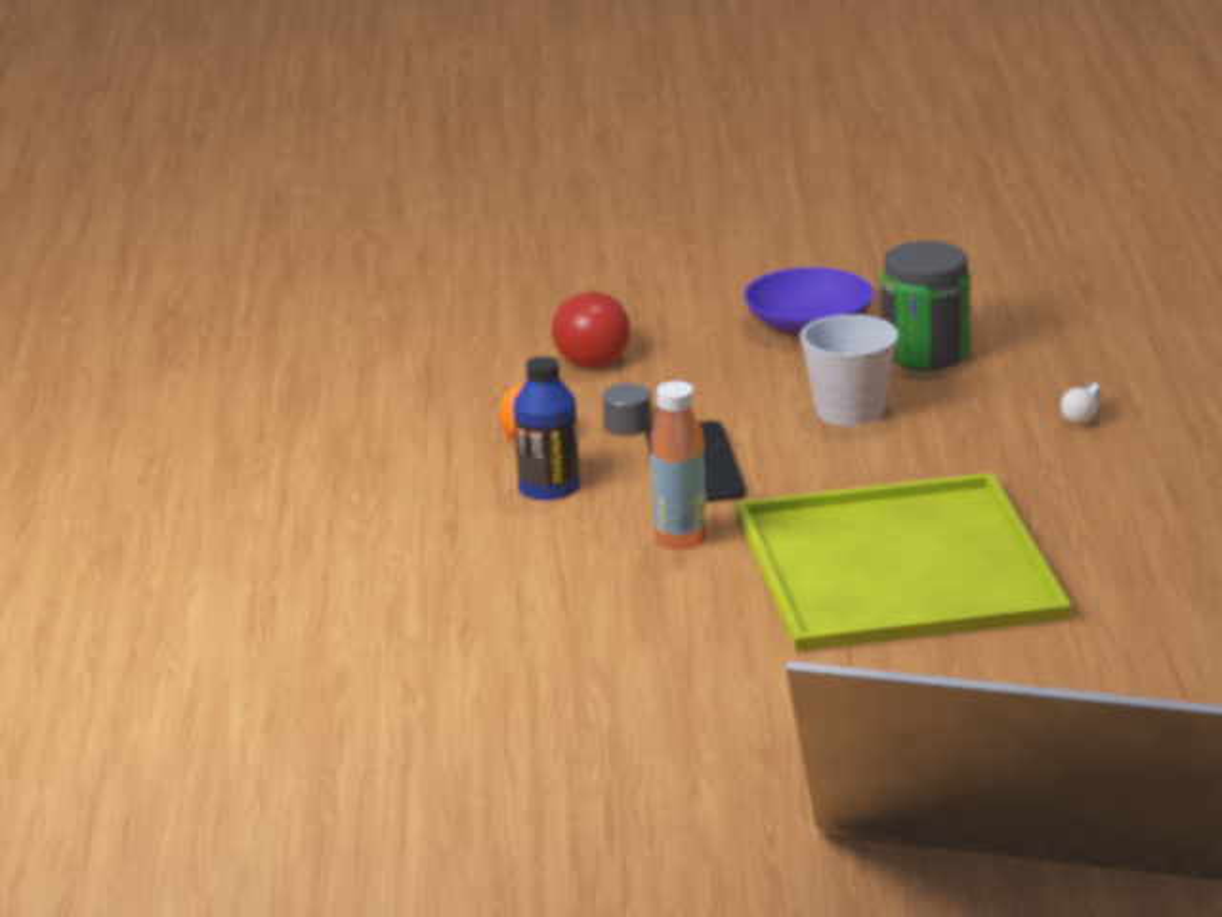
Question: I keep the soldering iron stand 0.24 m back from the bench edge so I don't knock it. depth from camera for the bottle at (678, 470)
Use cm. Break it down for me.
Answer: Physical span ~ 4.5 cm
Endpoints: (651, 466), (703, 465)
Span in pixels = sqrt((703 - 651)**2 + (466 - 465)**2) = 52 px
Focal length ~ 3470 px
Depth = focal length * physical span / span in pixels = 3470 * 4.5 / 52 = 300.3 cm
